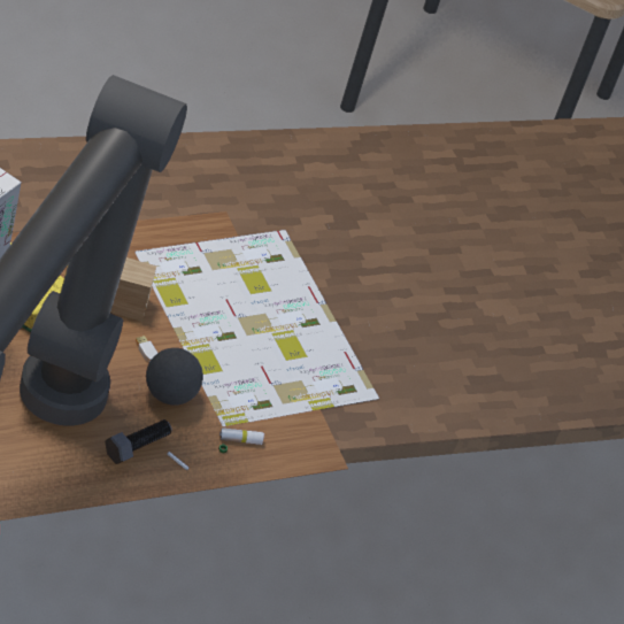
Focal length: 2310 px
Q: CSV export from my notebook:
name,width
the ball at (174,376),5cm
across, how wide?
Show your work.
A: Physical span: about 5.0 cm, as given
No estimate is needed, so the answer is 5.0 cm.
